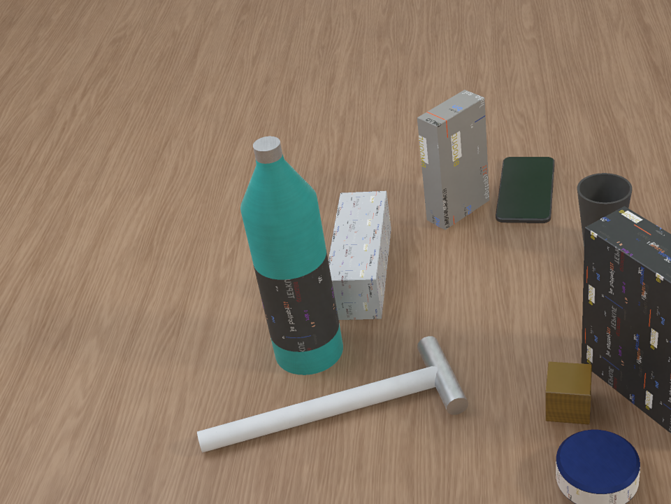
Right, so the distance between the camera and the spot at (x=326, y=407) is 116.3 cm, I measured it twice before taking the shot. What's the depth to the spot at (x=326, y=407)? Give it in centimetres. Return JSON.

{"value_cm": 116.3}

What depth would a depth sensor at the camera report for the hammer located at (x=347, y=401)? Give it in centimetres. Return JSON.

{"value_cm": 116.6}

